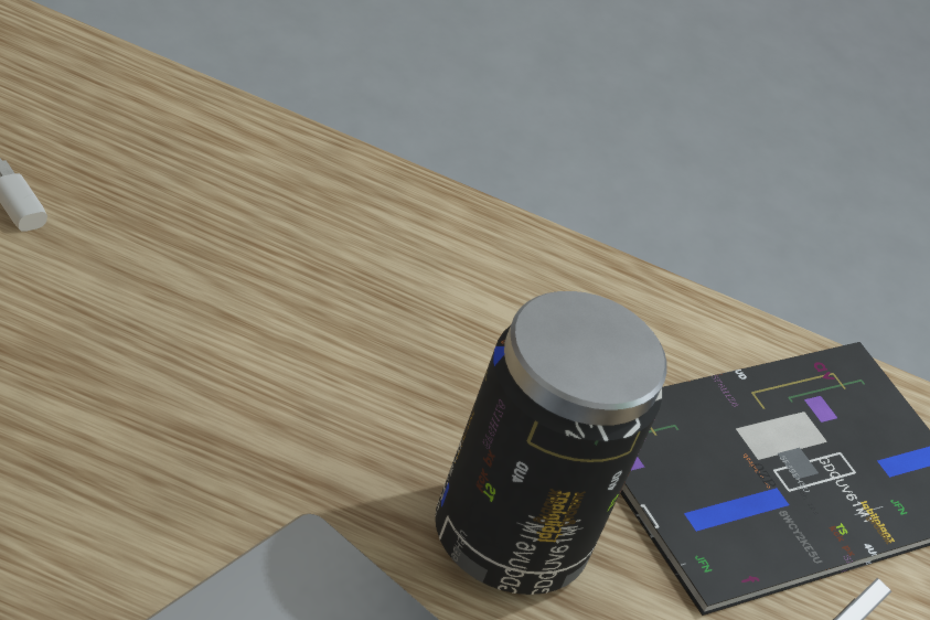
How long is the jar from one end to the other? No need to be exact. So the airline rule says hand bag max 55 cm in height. Approximately 16 cm.
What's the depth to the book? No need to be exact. Approximately 111 cm.
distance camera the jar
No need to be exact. Approximately 92 cm.
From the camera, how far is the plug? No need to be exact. Approximately 108 cm.
